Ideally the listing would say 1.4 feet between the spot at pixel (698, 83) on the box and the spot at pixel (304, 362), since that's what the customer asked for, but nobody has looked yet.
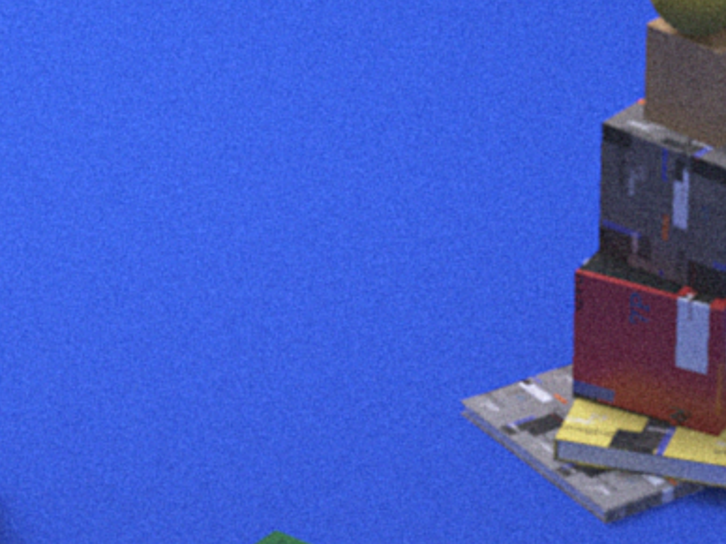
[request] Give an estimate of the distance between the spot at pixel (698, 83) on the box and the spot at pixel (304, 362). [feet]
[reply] 1.2 feet.
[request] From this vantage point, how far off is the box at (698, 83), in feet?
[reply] 11.1 feet.
